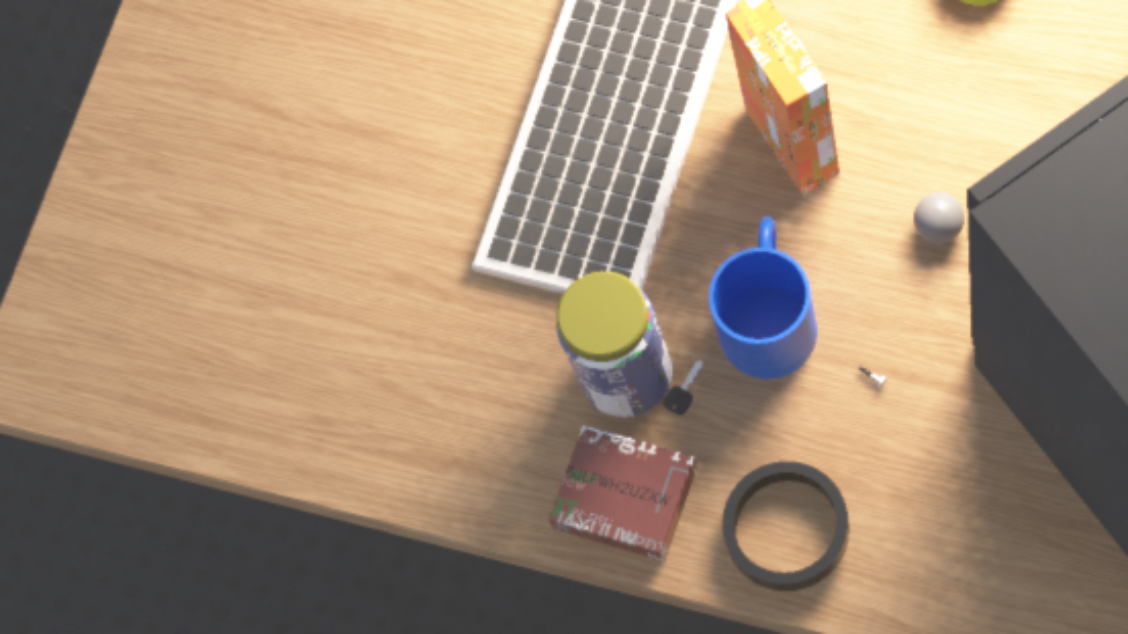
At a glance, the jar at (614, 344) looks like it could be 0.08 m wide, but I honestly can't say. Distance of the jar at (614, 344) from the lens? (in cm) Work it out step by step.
Real span ≈ 6.9 cm
Opposite edges: (570, 364), (657, 323)
Apparent span = √((657 - 570)² + (364 - 323)²) = 96 px
Focal length ≈ 2800 px
Depth = focal length × real span / apparent span = 2800 × 6.9 / 96 = 201.2 cm
